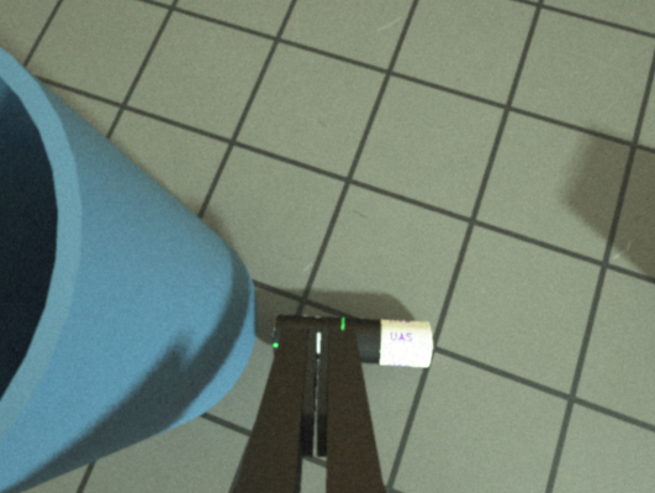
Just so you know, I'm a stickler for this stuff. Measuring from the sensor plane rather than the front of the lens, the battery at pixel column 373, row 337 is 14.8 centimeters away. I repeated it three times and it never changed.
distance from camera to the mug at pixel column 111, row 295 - 6.5 centimeters
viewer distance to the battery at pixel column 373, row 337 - 14.8 centimeters
